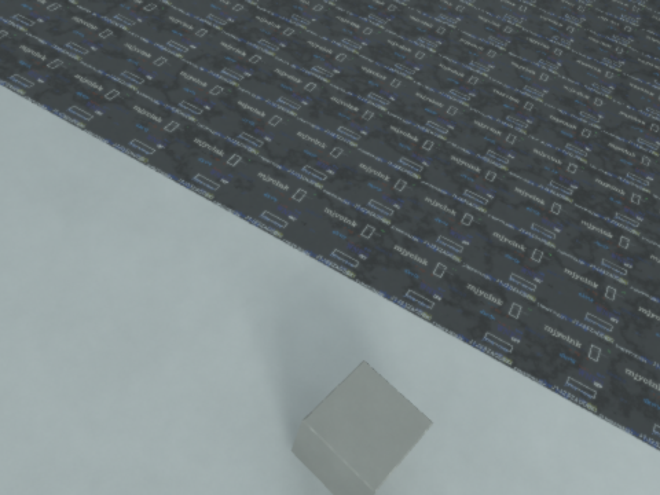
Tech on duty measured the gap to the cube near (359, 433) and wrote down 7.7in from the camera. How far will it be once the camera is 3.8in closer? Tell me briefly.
That would be 3.9in.

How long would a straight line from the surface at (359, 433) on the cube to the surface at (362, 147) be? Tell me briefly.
From the surface at (359, 433) on the cube to the surface at (362, 147) it is 37.5in.

